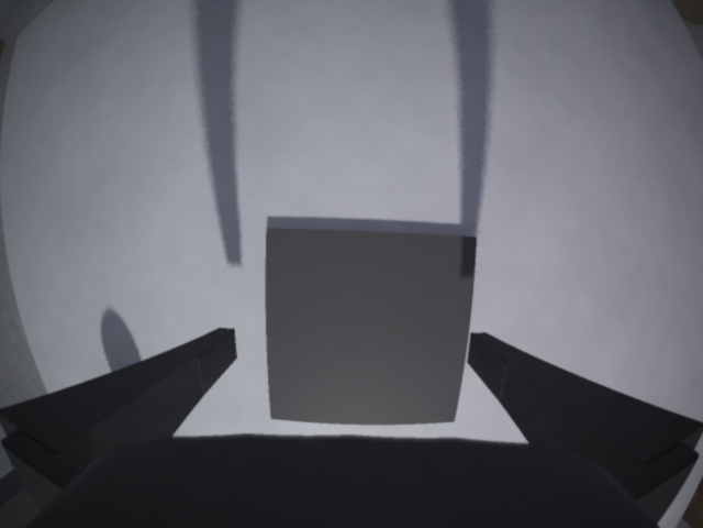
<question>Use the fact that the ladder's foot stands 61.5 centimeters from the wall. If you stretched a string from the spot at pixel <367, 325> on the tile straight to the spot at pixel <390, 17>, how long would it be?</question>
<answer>about 16.2 centimeters</answer>
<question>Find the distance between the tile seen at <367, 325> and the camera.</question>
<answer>about 14.1 centimeters</answer>
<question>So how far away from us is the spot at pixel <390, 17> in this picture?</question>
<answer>about 13 centimeters</answer>
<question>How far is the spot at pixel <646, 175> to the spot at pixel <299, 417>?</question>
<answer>about 26.6 centimeters</answer>
